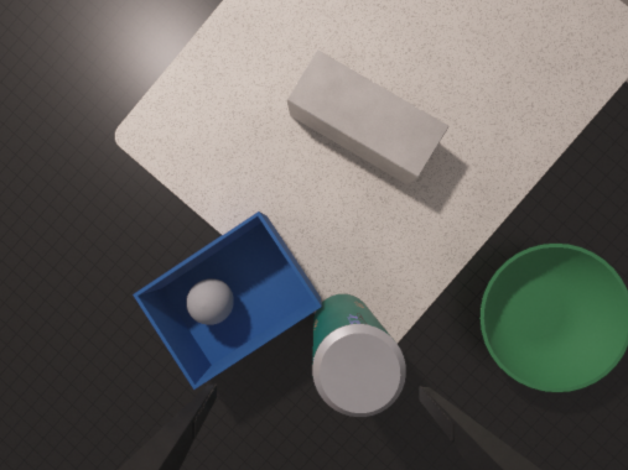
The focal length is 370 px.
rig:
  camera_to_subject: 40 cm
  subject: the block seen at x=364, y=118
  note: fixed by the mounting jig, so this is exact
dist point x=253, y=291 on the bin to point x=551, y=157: 39 cm.
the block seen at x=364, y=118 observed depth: 40 cm.
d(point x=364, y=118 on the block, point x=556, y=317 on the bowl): 32 cm.
